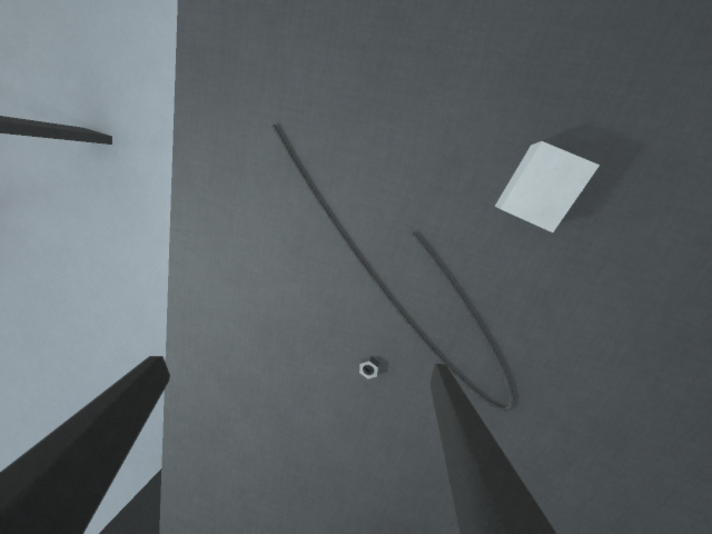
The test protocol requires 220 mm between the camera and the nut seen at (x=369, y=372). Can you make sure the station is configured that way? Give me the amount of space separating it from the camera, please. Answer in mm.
271
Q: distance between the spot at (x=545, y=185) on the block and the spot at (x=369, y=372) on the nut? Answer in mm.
198
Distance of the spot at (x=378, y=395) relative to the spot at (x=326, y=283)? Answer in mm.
117
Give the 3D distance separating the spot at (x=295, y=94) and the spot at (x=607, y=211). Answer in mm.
231
